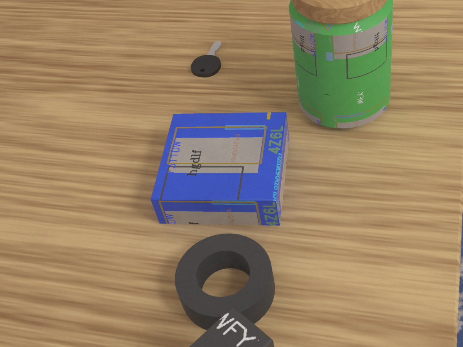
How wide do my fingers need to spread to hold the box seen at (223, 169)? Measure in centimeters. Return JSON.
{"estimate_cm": 8.4}
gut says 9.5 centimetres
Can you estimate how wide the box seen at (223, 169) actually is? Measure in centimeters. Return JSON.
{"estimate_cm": 8.4}
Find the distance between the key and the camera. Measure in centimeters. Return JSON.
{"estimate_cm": 56.2}
